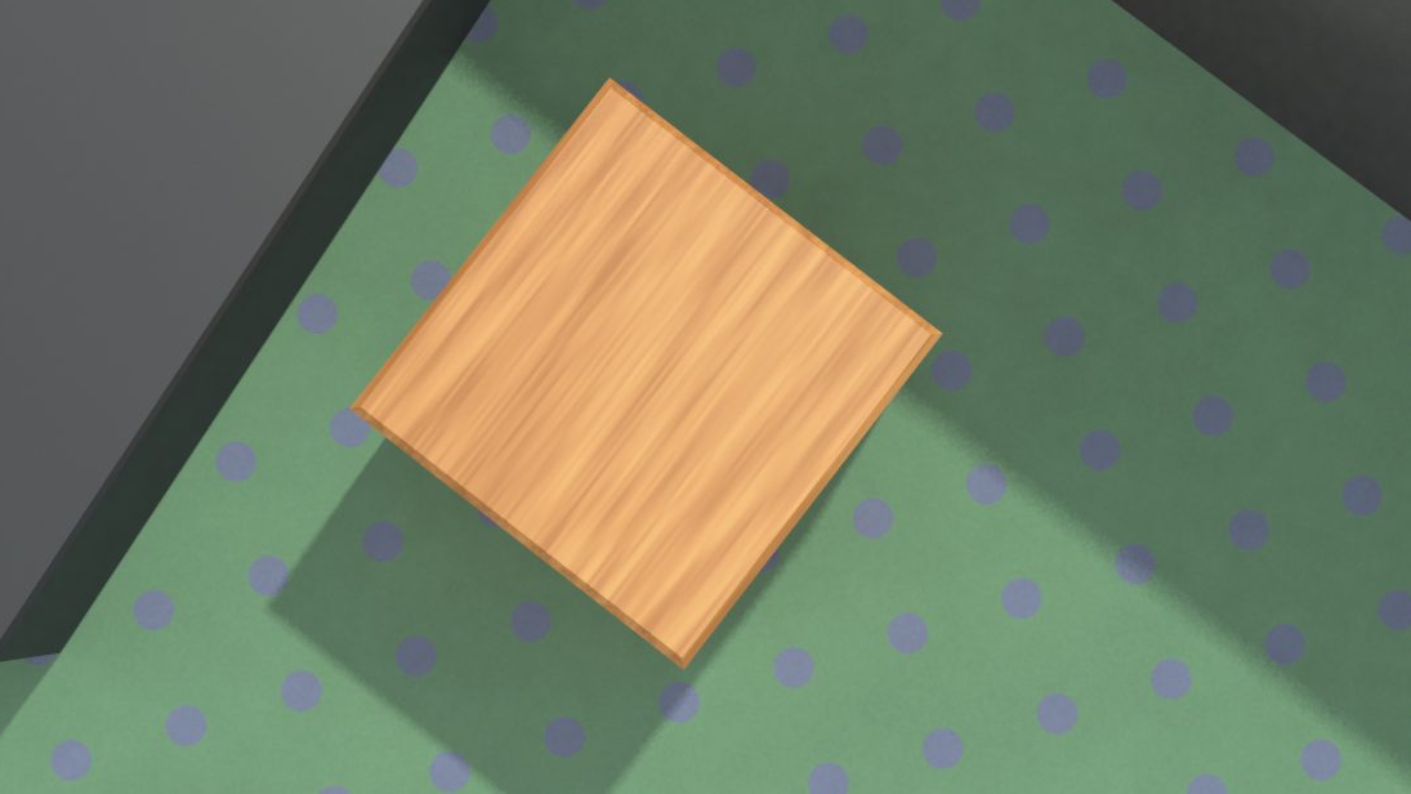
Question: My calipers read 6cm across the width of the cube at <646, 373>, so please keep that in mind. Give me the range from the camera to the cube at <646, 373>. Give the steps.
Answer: Real span: about 6.0 cm (given)
Opposite edges: (480, 242), (812, 501)
Span in pixels = sqrt((812 - 480)^2 + (501 - 242)^2) = 421 px
Focal length: about 3030 px
Depth = focal length * real span / span in pixels = 3030 * 6.0 / 421 = 43.2 cm
